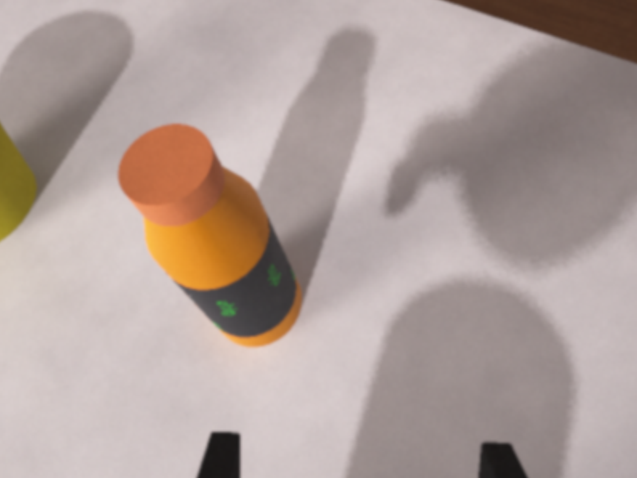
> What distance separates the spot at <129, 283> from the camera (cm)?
29.3 centimeters.
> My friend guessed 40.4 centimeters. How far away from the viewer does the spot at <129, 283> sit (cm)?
29.3 centimeters.
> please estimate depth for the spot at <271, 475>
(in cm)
24.3 centimeters.
